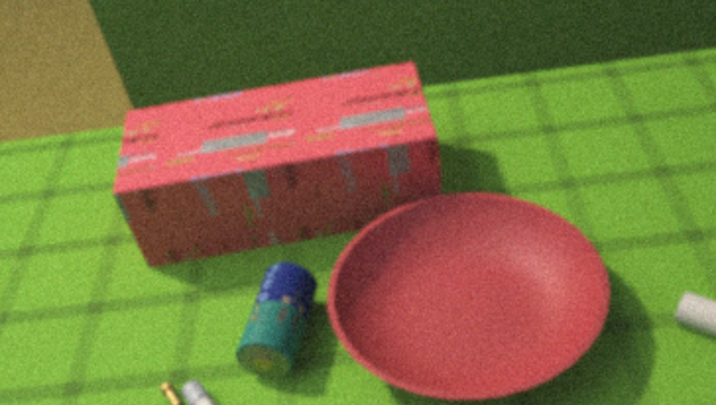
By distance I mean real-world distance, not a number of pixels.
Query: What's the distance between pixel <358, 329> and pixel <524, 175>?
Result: around 146 millimetres
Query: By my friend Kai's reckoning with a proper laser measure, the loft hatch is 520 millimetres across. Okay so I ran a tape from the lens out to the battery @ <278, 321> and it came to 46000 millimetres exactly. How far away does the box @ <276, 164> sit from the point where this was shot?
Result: around 370 millimetres
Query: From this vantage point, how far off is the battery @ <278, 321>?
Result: Roughly 329 millimetres. The 46000 millimetres figure must have the wrong number or unit.
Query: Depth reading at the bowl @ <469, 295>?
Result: around 352 millimetres
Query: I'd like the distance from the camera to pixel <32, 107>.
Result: around 1929 millimetres
